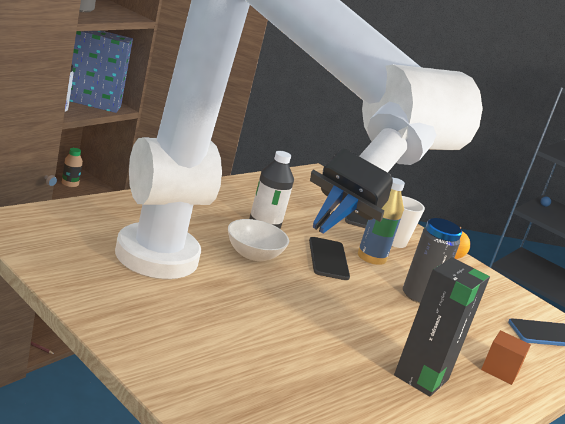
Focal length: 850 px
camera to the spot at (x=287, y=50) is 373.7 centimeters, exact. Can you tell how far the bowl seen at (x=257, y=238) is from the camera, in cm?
159.1
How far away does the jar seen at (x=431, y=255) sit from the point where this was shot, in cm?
150.1
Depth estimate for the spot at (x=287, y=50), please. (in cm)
373.7
